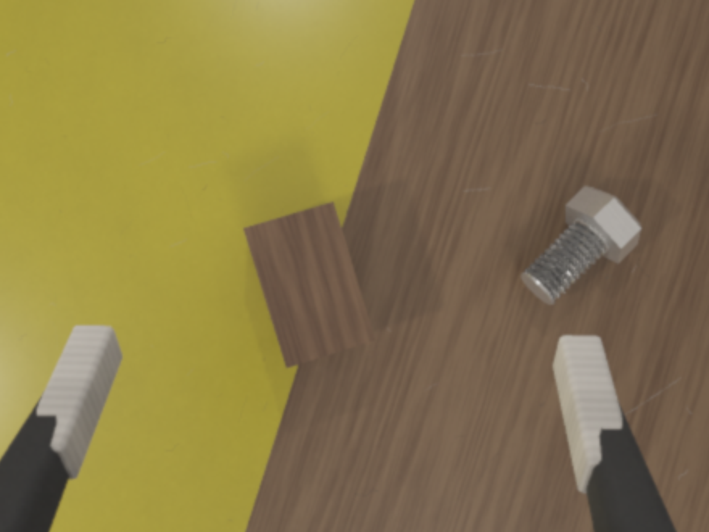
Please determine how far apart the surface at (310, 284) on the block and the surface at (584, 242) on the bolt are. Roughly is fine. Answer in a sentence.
It comes to 12cm.
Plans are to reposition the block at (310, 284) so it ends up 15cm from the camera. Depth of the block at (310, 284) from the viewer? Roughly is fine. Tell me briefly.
Looks like 29cm.
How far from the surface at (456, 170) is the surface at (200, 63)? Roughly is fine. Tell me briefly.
12cm or so.
